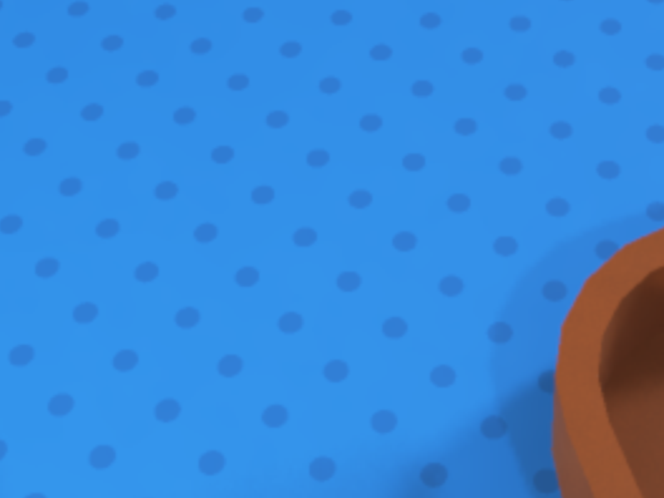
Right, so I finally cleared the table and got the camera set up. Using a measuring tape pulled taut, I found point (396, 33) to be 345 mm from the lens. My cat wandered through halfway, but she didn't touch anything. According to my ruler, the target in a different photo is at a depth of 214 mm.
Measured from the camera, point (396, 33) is 345 mm away.
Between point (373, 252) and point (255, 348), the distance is 32 mm.
